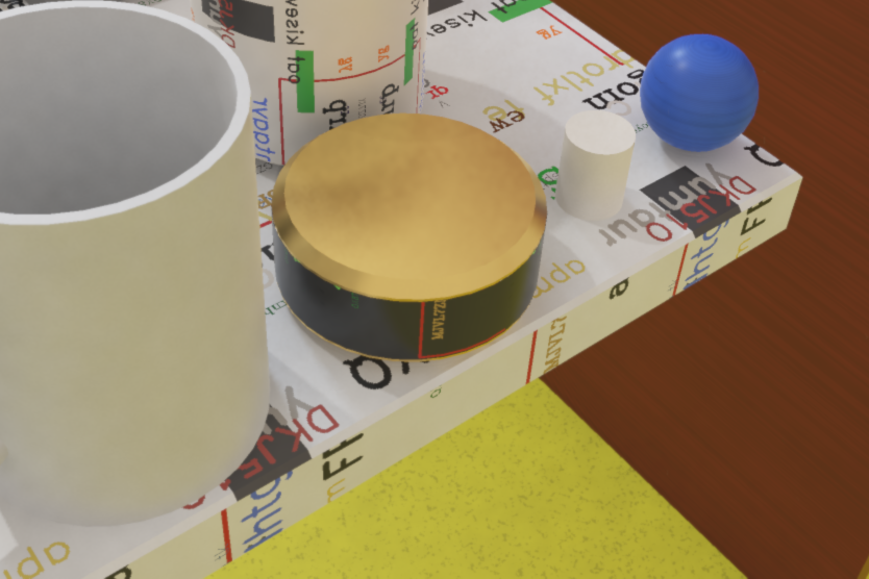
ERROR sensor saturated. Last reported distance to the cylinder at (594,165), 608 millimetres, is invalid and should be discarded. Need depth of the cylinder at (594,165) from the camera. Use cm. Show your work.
Physical span ≈ 3.7 cm
Edges: (583, 219), (604, 112)
Span in the image = sqrt((604 - 583)^2 + (219 - 112)^2) = 109 px
Focal length ≈ 1220 px
Distance from the camera = focal length * physical span / span in the image = 1220 * 3.7 / 109 = 41.4 cm
